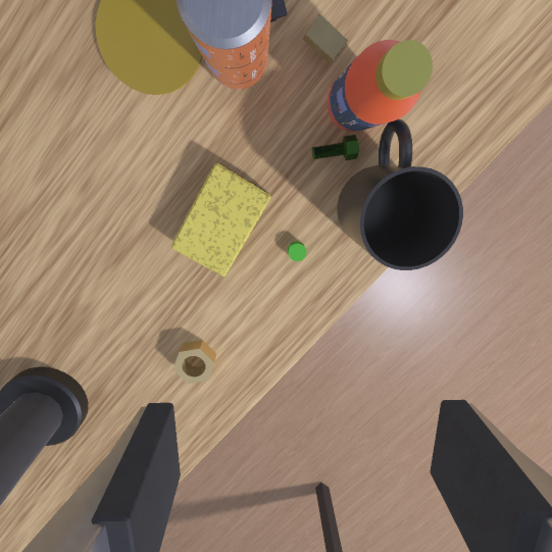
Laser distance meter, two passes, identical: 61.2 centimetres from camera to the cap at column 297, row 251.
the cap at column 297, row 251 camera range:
61.2 centimetres.
